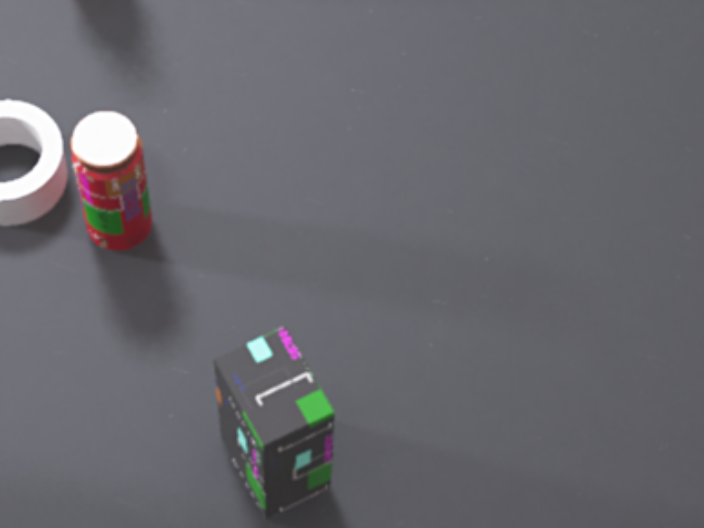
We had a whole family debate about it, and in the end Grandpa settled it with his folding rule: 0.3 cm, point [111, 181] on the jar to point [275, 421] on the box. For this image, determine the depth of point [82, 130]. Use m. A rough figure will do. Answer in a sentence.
Point [82, 130] sits about 1.5 m away.

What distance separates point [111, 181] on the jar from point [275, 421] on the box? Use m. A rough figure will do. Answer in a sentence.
About 0.3 m, going by the photo. Is 0.3 cm a typo?

